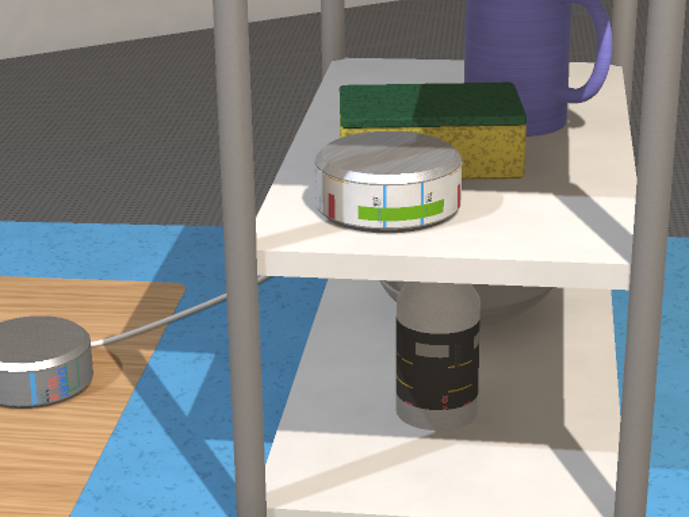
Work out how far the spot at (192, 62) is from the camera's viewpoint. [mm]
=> 4282
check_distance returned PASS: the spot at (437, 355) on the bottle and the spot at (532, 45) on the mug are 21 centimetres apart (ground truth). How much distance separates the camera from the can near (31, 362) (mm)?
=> 1060
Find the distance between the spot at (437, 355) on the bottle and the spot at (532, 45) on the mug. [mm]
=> 210
